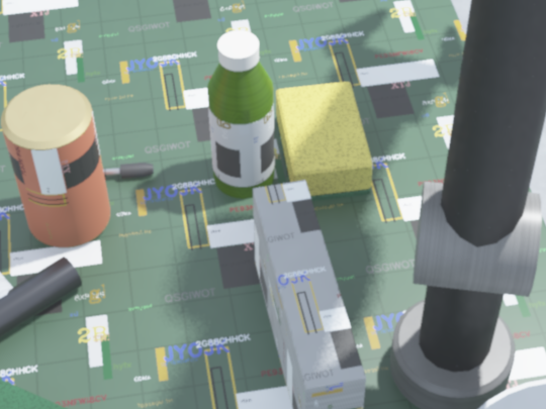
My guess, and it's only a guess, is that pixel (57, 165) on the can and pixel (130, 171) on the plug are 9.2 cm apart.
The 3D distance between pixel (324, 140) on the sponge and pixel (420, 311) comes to 17.8 cm.
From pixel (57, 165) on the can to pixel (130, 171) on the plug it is 12.2 cm.
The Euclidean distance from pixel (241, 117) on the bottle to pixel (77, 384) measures 23 cm.
